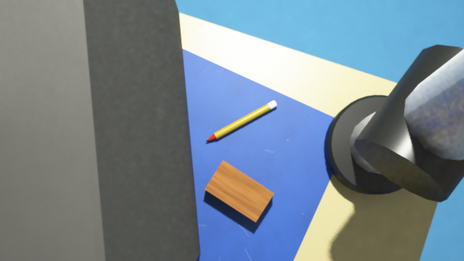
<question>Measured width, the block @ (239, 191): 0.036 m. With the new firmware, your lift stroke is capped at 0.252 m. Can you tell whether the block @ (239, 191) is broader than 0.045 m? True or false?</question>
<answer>False</answer>
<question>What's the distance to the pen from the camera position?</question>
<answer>About 0.471 m</answer>
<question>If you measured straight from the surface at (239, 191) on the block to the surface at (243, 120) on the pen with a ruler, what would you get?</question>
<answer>About 0.077 m</answer>
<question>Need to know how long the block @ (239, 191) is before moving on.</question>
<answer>About 0.063 m</answer>
